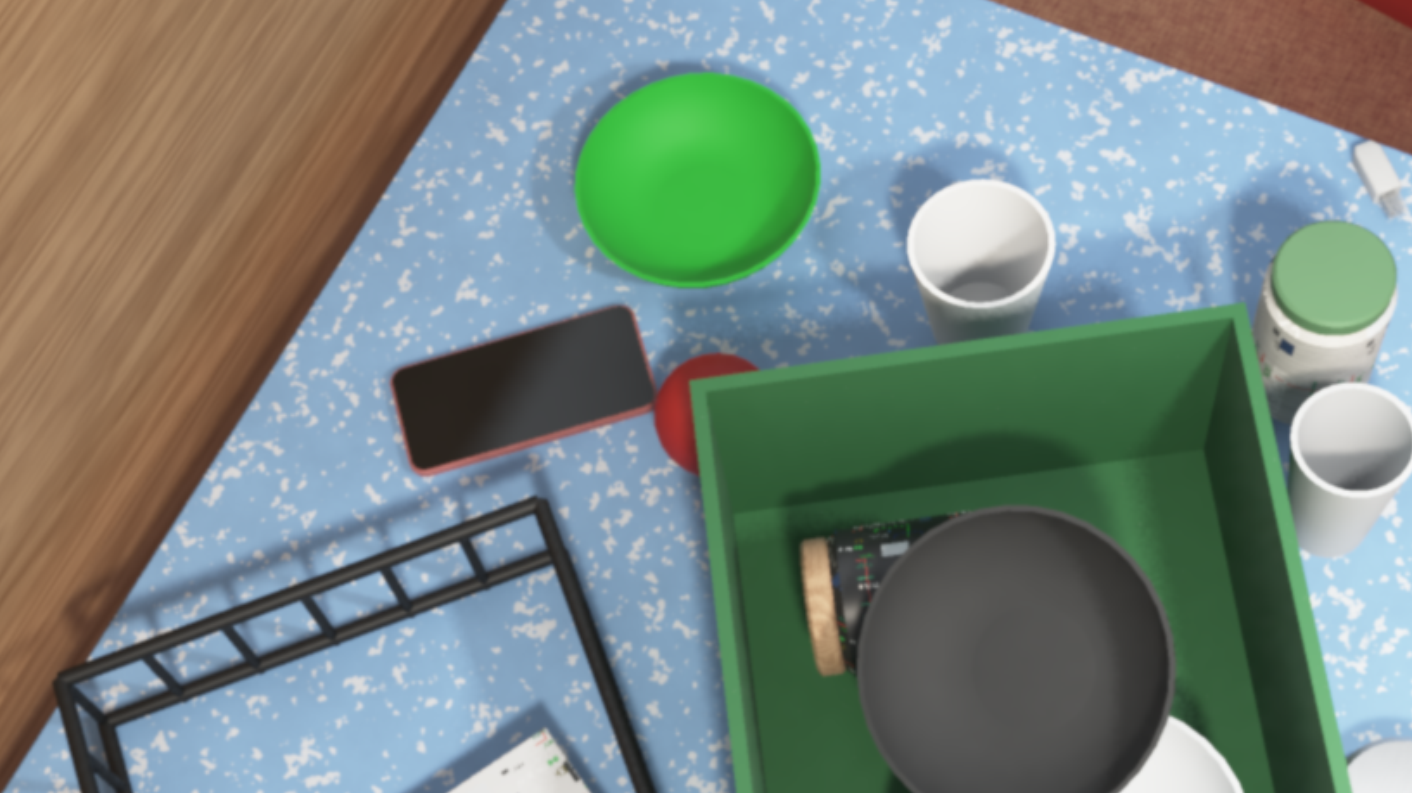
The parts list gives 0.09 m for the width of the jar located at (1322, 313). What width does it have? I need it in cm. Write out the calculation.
True span = 9.0 cm (your figure)
So the width is 9.0 cm.
